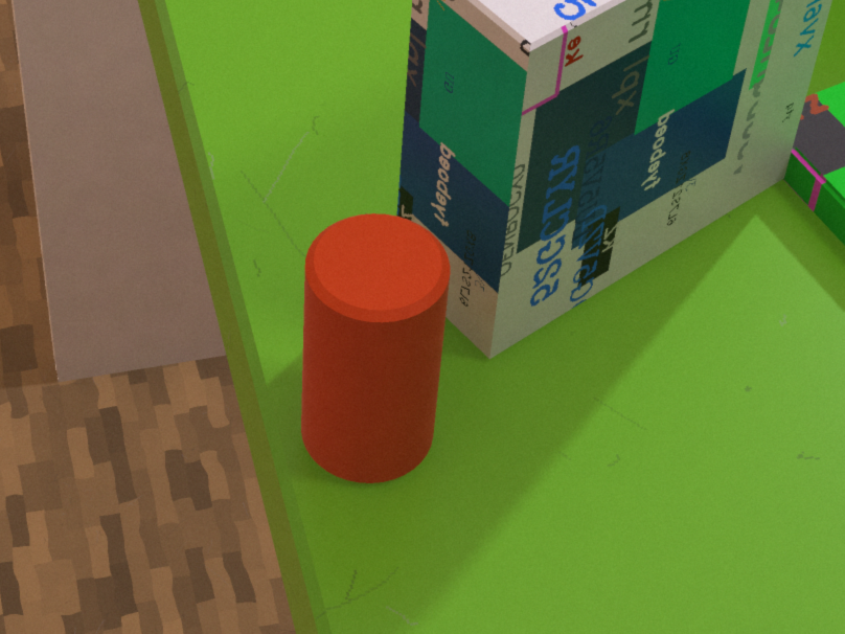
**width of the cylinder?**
0.9 inches.

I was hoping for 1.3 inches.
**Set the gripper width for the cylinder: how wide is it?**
0.9 inches.

